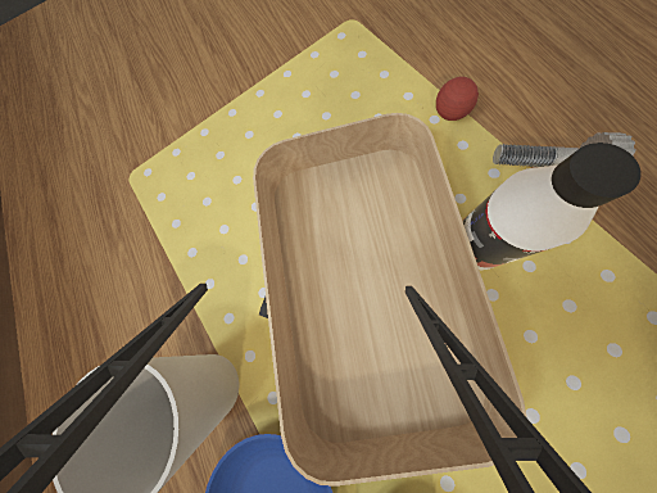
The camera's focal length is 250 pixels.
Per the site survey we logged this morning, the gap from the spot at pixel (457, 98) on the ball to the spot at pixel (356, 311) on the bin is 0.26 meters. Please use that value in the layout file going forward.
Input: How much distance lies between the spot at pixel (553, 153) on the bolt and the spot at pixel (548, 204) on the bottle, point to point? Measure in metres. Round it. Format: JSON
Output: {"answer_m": 0.16}
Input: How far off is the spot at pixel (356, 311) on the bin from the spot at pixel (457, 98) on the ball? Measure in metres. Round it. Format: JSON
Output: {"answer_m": 0.26}
